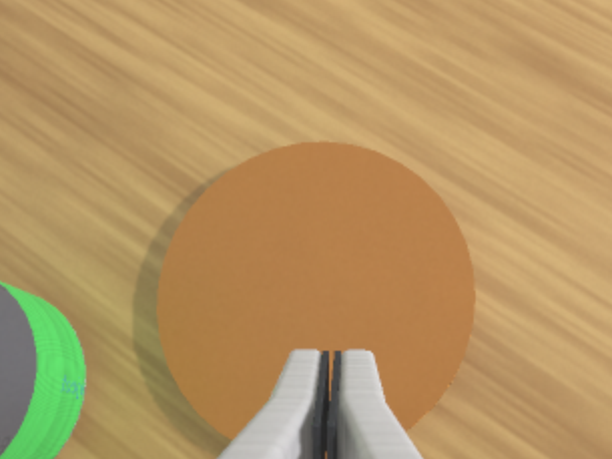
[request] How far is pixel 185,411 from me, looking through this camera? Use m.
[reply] Pixel 185,411 sits 0.229m from the camera.
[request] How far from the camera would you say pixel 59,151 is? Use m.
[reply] Measured from the camera, pixel 59,151 is 0.254m away.
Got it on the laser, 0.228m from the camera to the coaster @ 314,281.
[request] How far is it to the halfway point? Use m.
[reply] That comes to 0.114m.
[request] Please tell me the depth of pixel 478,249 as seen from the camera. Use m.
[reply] The depth of pixel 478,249 is 0.228m.
